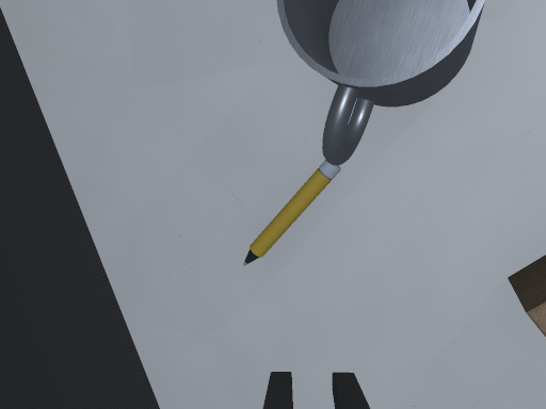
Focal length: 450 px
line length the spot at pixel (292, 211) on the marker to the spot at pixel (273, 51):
0.102 m
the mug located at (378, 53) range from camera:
0.26 m
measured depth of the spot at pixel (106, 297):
1.346 m
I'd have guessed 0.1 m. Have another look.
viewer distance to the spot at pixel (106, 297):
1.346 m
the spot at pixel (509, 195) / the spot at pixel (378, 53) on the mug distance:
0.108 m
